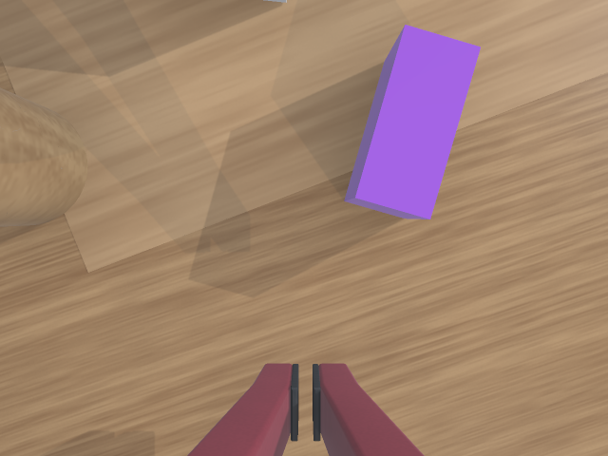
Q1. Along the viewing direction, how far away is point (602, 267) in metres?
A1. 0.185 metres

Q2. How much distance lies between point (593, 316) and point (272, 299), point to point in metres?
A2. 0.138 metres

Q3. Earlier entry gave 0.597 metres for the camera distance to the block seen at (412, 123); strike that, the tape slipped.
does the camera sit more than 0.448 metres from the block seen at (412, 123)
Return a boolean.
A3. false

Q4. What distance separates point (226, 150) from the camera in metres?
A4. 0.181 metres

